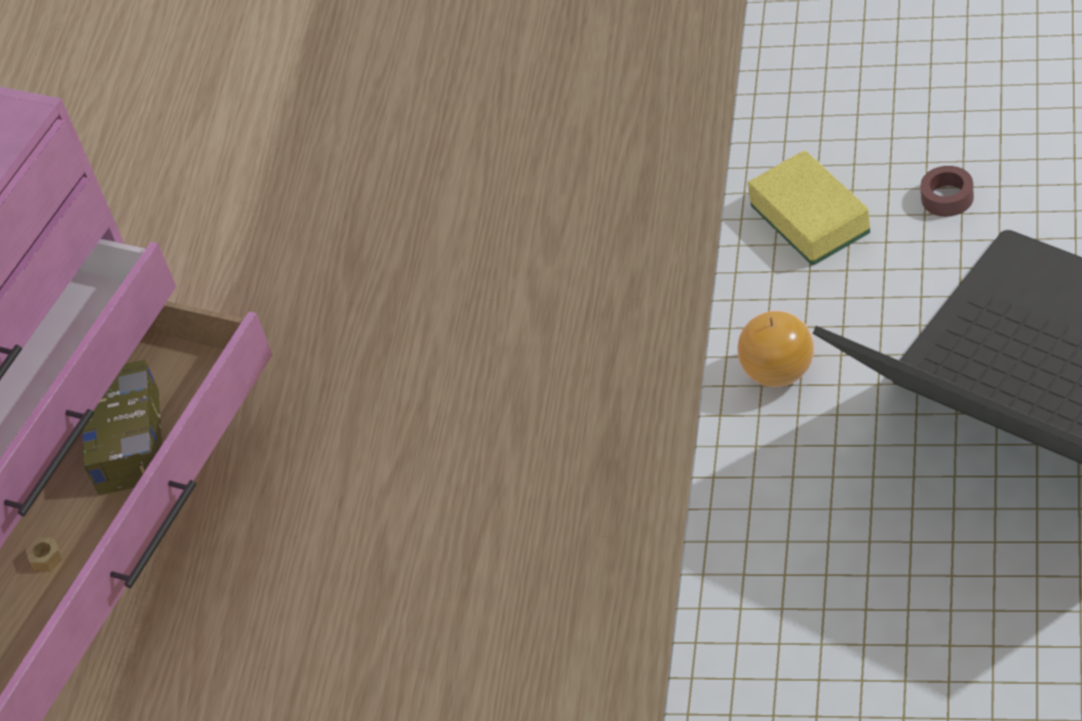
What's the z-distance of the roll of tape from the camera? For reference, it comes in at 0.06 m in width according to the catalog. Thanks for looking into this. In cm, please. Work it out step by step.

True size ≈ 6.0 cm (from the question)
Endpoints: (921, 191), (973, 191)
Apparent size = 973 − 921 = 52 px
Focal length ≈ 2430 px
Depth = focal length × true size / apparent size = 2430 × 6.0 / 52 = 280.4 cm
